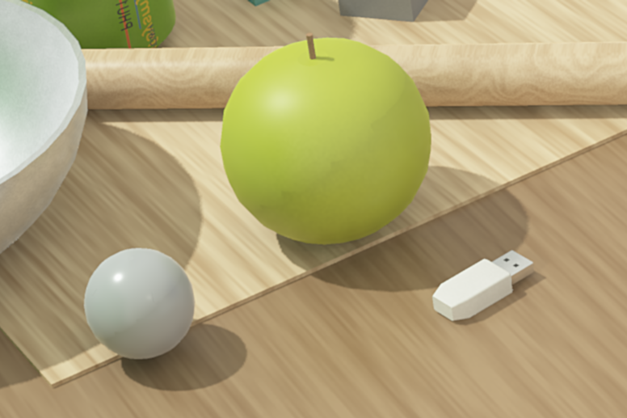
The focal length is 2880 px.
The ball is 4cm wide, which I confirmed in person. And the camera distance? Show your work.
Actual span: about 4.0 cm (given)
Opposite edges: (91, 327), (188, 279)
Span in pixels = sqrt((188 - 91)^2 + (327 - 279)^2) = 108 px
Distance from the camera = focal length * actual span / span in pixels = 2880 * 4.0 / 108 = 106.7 cm
